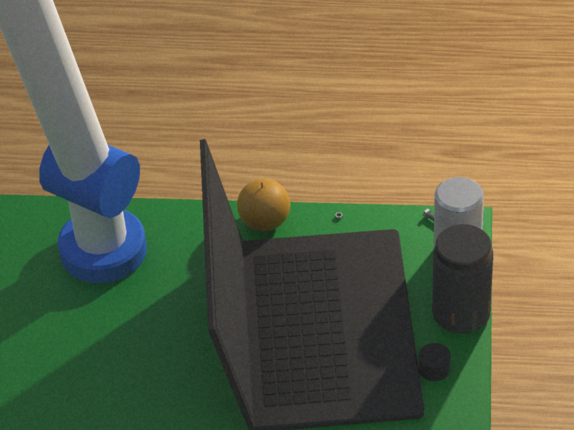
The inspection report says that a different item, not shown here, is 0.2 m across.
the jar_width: 0.08 m
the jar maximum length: 0.15 m
